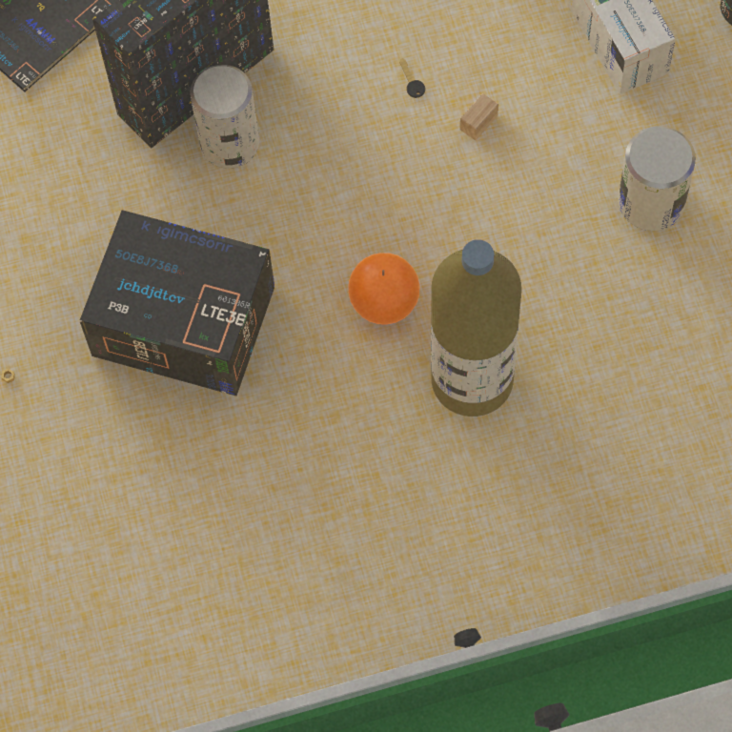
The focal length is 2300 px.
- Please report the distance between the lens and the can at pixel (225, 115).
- 8 feet
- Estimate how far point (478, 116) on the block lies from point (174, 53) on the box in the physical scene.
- 1.1 feet
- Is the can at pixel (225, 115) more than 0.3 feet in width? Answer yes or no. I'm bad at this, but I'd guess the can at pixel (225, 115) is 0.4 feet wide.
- no
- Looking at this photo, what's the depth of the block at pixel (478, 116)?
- 8.3 feet
